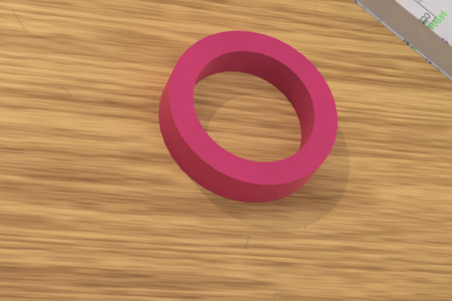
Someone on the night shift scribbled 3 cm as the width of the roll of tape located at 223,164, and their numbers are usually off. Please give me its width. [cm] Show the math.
Distance ≈ 75.2 cm
Endpoints: (169, 78), (326, 156)
Apparent size = √((326 - 169)² + (156 - 78)²) = 175 px
Focal length ≈ 1280 px
Actual size = distance × apparent size / focal length = 75.2 × 175 / 1280 = 10.3 cm
